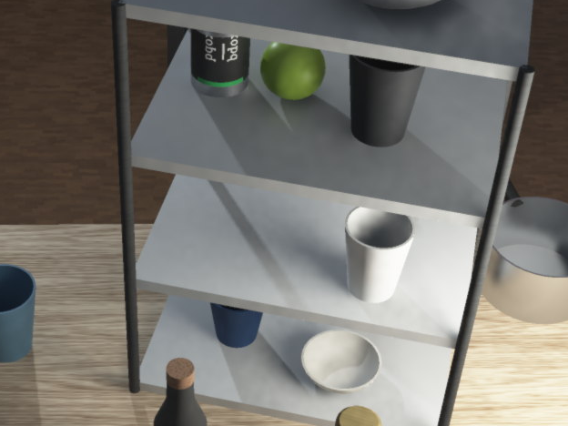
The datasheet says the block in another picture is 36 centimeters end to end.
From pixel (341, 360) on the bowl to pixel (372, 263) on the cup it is 26.8 centimeters.
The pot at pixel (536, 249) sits 175.8 centimeters from the camera.
